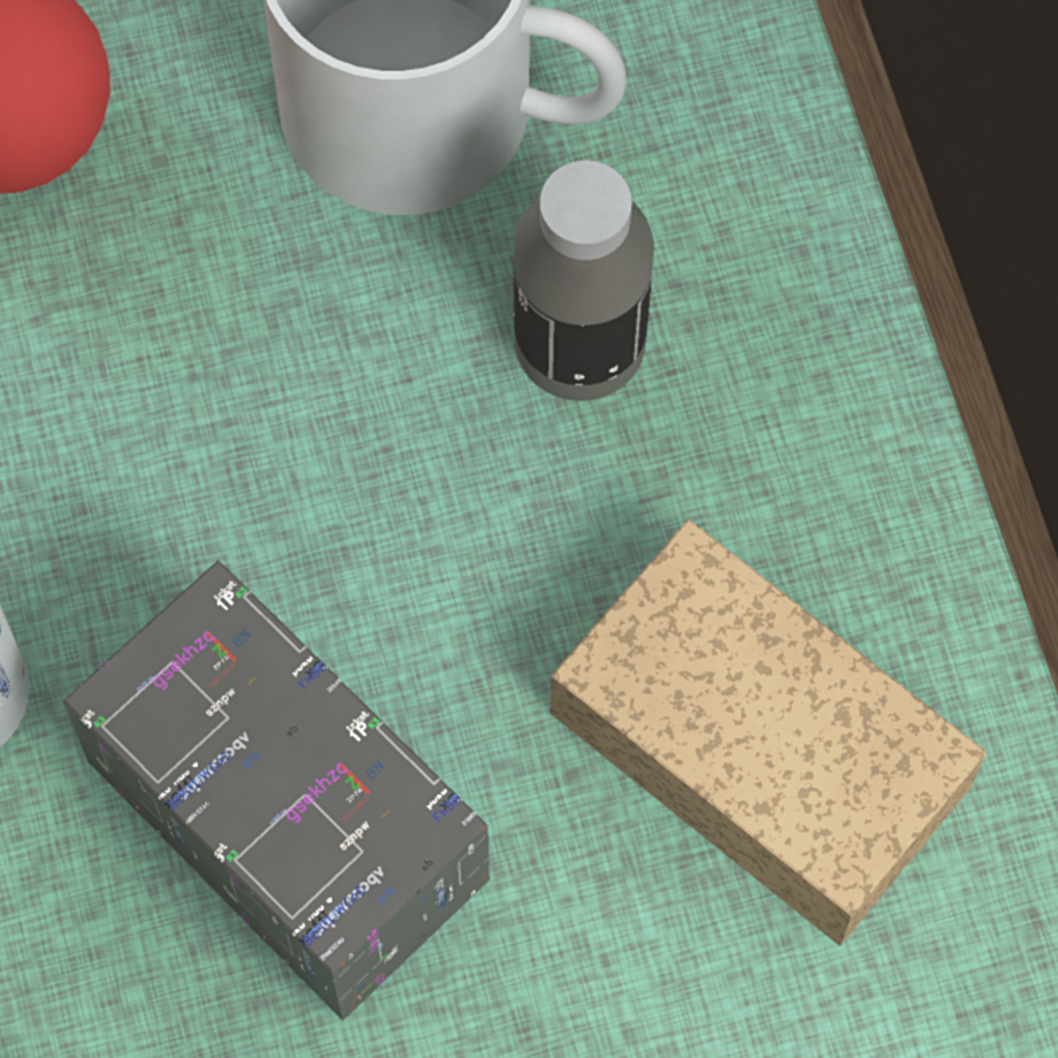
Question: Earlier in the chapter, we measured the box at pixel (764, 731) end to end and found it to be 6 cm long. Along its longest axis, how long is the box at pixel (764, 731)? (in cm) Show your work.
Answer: Physical size = 6.0 cm (from the question)
Answer: 6.0 cm
